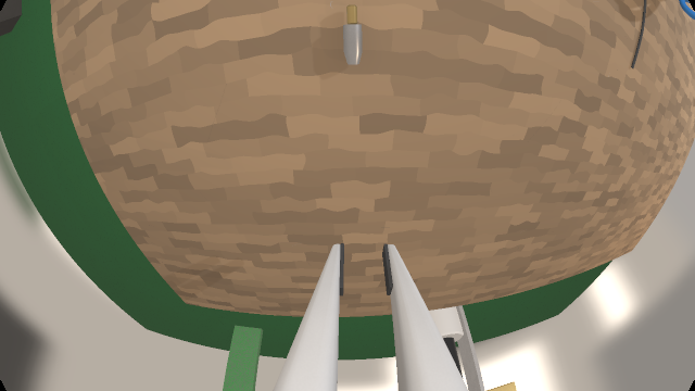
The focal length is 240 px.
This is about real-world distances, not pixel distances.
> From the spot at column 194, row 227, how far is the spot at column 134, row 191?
74 mm
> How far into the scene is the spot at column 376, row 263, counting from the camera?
234 mm
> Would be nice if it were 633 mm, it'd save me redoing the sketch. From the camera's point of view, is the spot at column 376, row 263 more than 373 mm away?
no
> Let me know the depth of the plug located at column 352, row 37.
106 mm
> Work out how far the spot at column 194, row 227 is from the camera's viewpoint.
200 mm
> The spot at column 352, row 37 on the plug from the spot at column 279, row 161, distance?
93 mm
